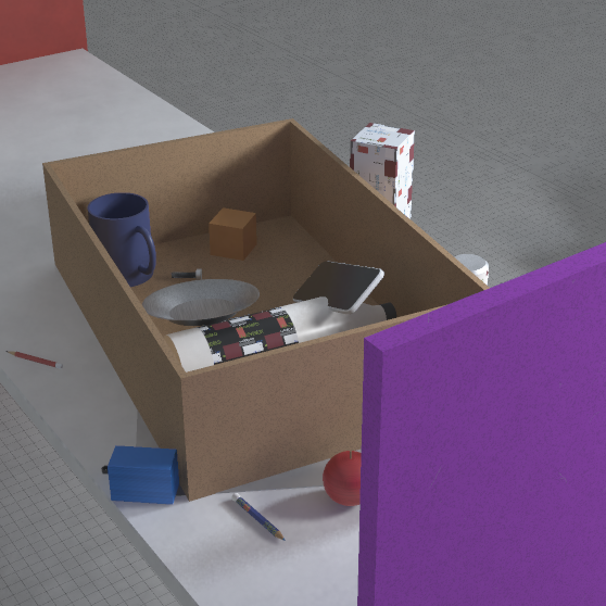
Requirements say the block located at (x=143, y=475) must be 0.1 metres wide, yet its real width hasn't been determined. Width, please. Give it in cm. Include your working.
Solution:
Distance from the camera ≈ 131.9 cm
Opposite edges: (108, 472), (179, 477)
Size in the image = √((179 − 108)² + (477 − 472)²) = 71 px
Focal length ≈ 1180 px
Real size = distance from the camera × size in the image / focal length = 131.9 × 71 / 1180 = 7.9 cm
